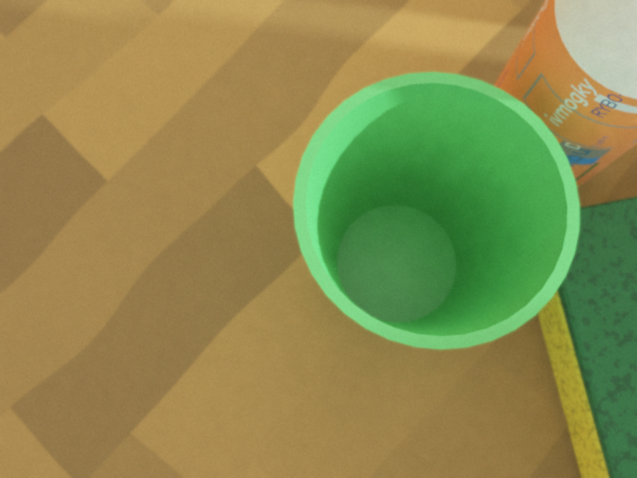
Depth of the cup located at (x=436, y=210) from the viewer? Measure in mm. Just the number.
234
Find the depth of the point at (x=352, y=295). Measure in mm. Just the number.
235
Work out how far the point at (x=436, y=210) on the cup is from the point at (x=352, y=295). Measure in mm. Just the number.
42
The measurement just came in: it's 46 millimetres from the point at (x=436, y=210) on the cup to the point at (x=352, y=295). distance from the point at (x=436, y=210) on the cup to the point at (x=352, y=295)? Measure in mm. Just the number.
46
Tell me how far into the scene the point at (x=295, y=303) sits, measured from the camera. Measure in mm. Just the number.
261
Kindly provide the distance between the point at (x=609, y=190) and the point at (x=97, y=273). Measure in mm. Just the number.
209
